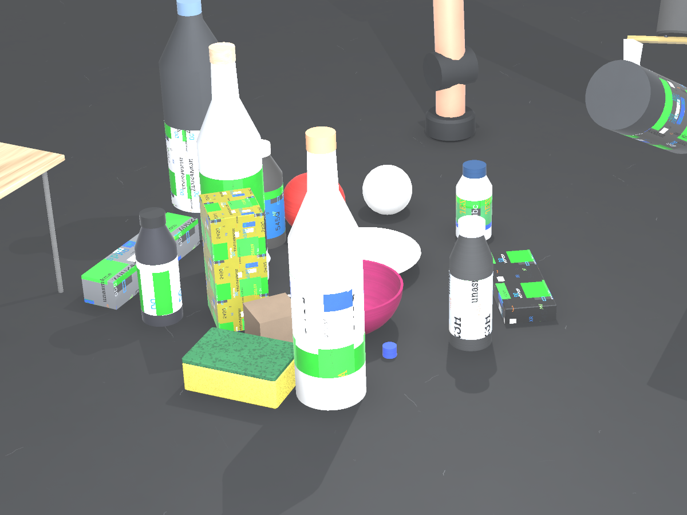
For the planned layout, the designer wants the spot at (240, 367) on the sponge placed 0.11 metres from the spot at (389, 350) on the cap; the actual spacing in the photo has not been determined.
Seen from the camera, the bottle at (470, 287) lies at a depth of 1.57 metres.
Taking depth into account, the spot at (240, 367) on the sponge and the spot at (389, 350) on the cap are 0.18 metres apart.
